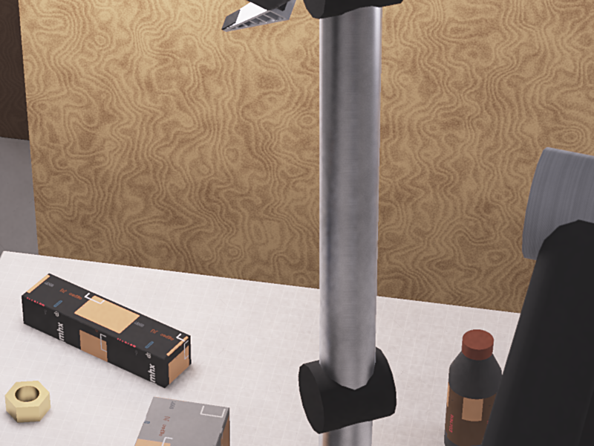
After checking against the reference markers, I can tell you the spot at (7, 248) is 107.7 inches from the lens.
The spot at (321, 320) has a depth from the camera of 50.6 inches.
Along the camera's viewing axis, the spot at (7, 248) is 107.7 inches out.
